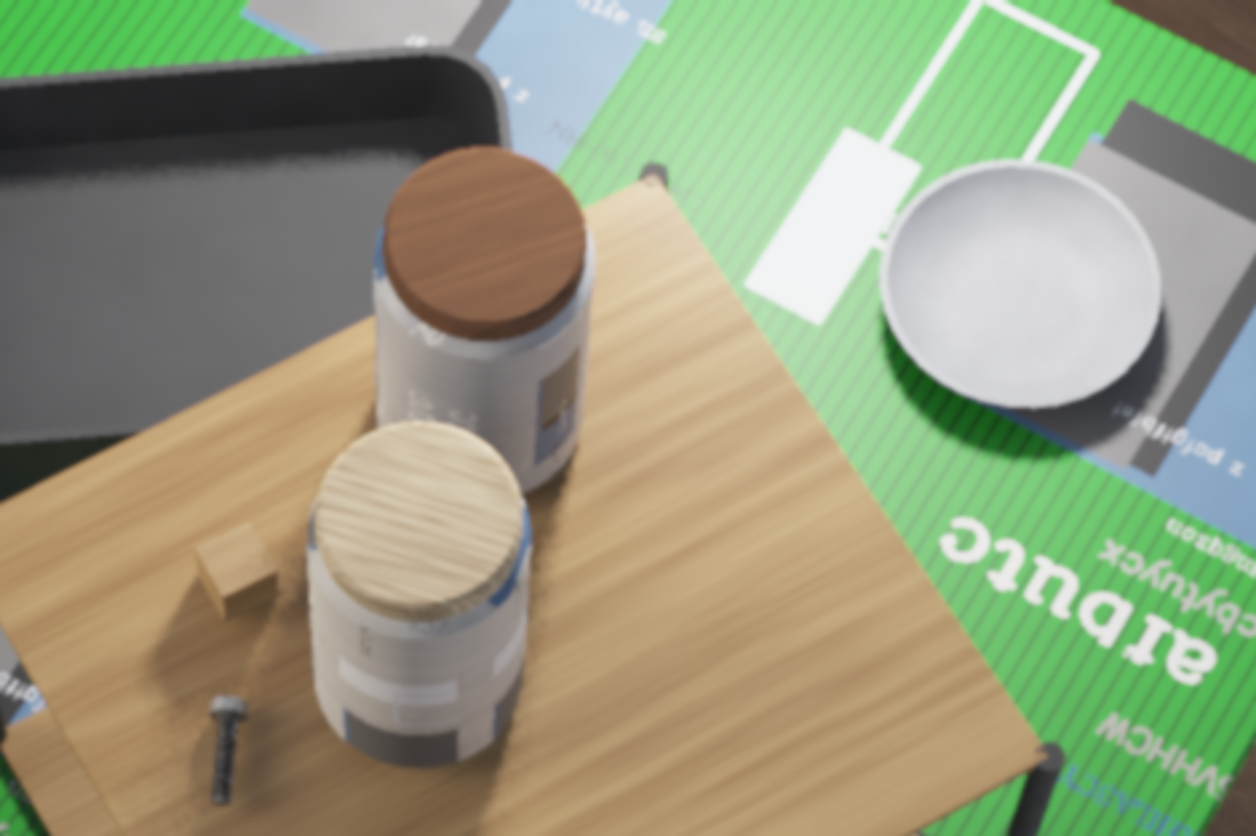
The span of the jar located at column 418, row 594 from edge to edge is 0.08 m.
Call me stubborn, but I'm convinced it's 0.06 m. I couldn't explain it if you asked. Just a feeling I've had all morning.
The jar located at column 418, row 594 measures 0.08 m across.
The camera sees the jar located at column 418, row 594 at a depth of 1.58 m.
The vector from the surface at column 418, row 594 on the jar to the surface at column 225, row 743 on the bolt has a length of 0.16 m.
